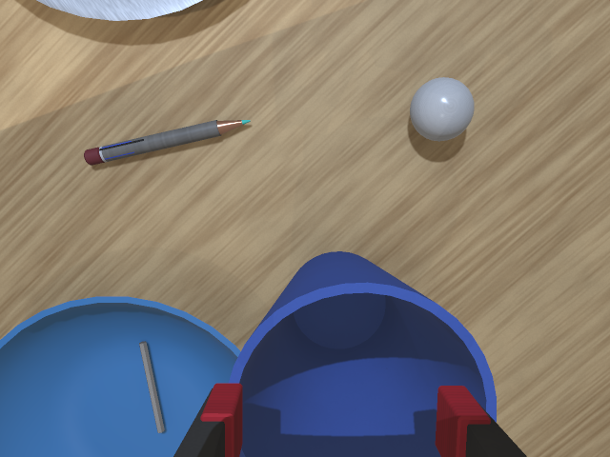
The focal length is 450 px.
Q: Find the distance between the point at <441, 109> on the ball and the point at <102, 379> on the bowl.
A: Approximately 22.4 cm.
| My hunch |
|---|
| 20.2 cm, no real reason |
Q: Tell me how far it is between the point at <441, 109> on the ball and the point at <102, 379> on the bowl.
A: About 22.4 cm, straight-line.
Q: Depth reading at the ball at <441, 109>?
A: 20.2 cm, roughly.
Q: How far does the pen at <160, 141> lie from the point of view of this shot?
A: Estimated at 22.7 cm.
